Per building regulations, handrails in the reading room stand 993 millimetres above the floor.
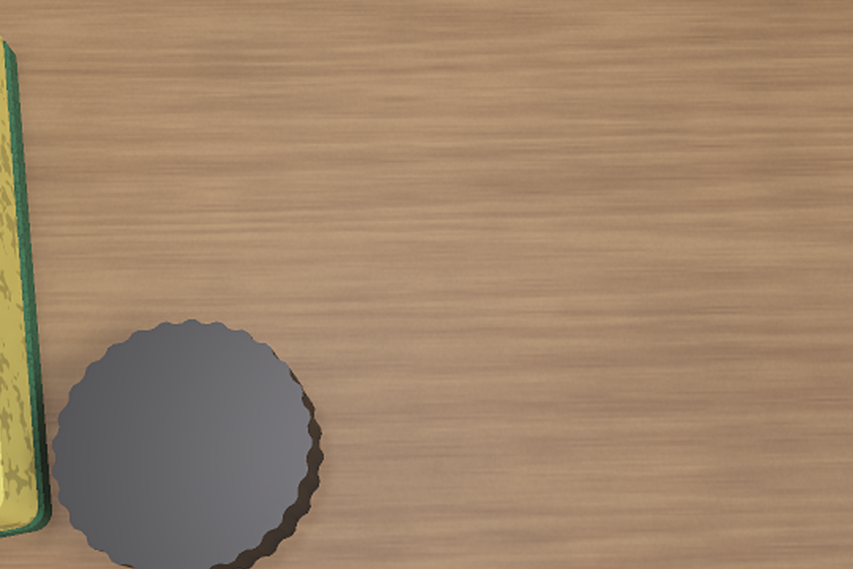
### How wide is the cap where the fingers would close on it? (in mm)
The cap: about 46 millimetres.

